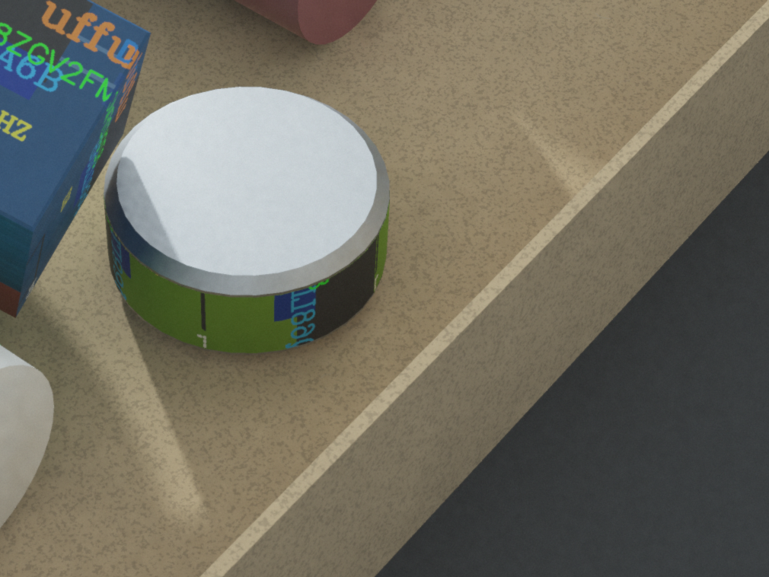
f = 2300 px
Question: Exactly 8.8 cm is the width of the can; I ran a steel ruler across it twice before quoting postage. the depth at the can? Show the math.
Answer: Physical size: about 8.8 cm (as stated)
Endpoints: (105, 220), (387, 220)
Size in the image = 387 - 105 = 282 px
Depth = focal length * physical size / size in the image = 2300 * 8.8 / 282 = 71.8 cm
